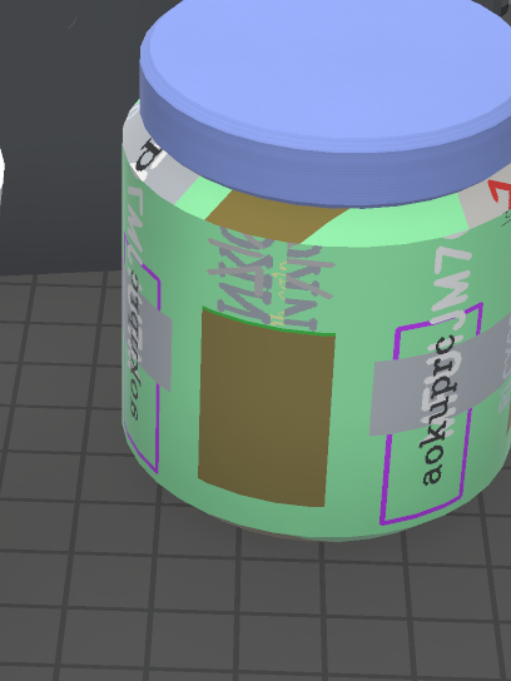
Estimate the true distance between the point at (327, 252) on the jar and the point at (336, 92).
32 mm

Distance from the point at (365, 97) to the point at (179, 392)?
71 mm

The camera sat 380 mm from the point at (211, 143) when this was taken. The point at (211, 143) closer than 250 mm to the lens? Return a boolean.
false

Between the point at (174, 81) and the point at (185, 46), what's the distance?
14 mm

